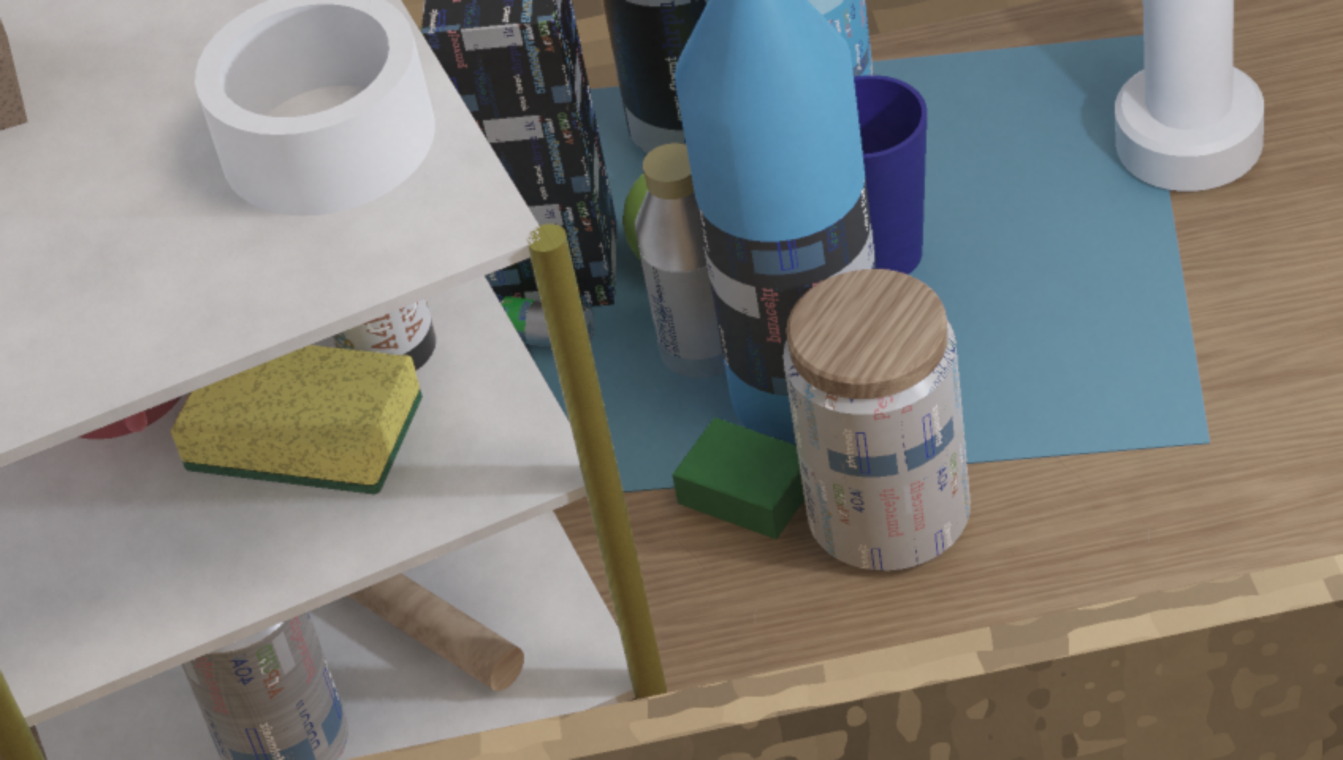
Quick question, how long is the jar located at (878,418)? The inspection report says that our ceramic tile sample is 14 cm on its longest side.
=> About 16 cm.
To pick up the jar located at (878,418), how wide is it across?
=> About 8 cm.
